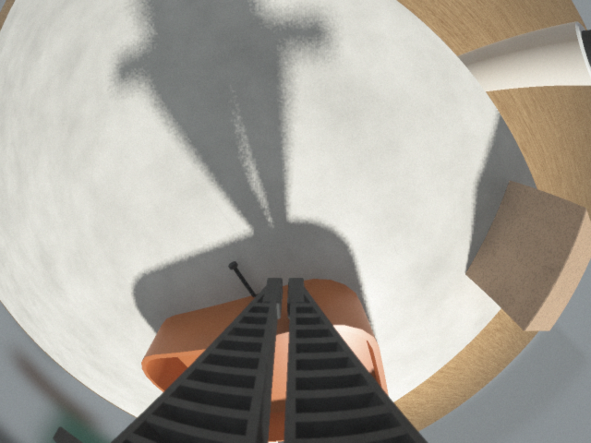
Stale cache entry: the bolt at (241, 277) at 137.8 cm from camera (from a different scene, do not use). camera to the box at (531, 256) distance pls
I'd estimate 9.3 cm.
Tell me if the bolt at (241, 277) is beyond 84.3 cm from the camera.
No
